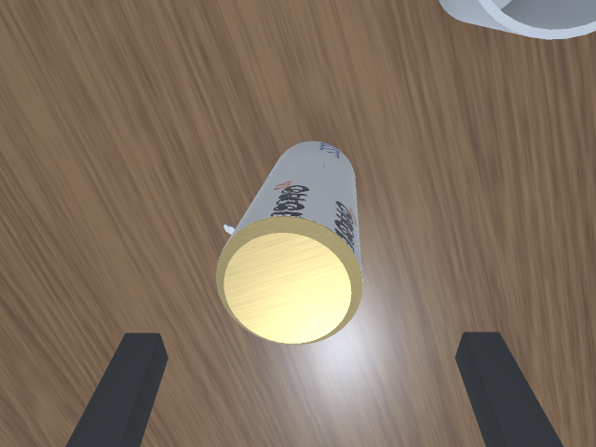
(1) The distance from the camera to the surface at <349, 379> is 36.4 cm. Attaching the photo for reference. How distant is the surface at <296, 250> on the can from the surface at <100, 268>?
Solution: About 25.7 cm
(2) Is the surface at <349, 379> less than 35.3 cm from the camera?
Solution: No
